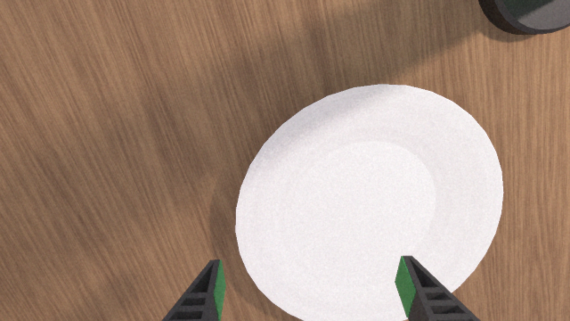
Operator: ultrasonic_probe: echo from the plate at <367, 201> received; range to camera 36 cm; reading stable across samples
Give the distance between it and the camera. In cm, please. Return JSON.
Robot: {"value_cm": 36}
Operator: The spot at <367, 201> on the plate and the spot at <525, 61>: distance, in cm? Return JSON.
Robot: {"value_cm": 20.7}
